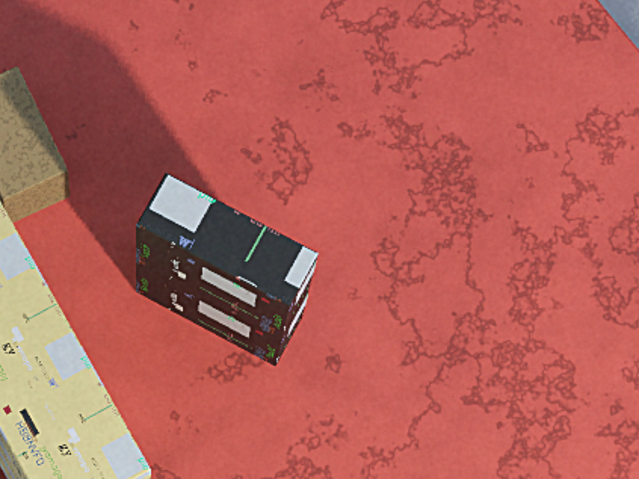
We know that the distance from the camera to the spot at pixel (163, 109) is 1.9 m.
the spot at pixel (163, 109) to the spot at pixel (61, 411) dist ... 0.3 m
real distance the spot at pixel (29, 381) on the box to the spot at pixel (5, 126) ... 0.2 m
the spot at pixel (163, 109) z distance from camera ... 1.9 m
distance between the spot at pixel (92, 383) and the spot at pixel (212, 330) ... 0.2 m
